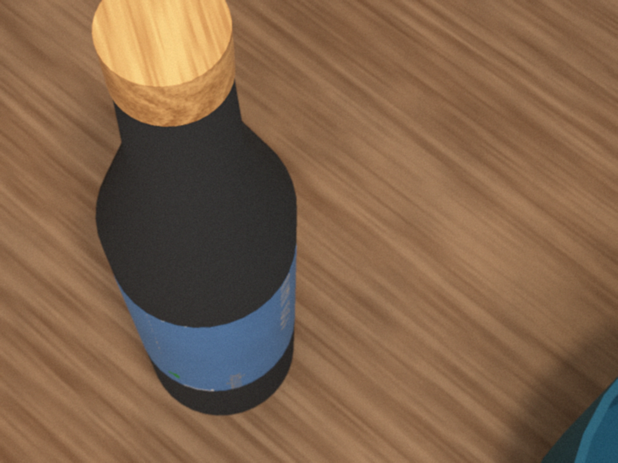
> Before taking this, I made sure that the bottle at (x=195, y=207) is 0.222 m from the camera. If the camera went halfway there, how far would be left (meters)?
0.111 m.
